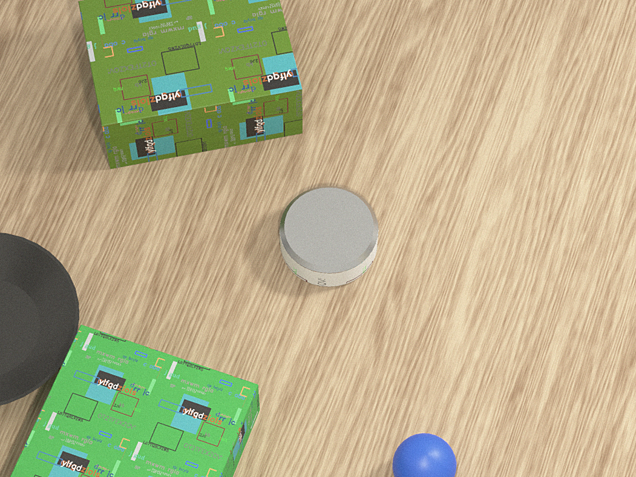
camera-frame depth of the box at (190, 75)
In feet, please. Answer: 5 feet.
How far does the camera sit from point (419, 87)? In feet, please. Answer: 5.3 feet.
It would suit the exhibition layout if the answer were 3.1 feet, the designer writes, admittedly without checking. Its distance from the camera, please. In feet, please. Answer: 5.3 feet.
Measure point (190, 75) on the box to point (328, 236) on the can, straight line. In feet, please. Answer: 0.6 feet.
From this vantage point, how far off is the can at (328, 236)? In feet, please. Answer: 5 feet.
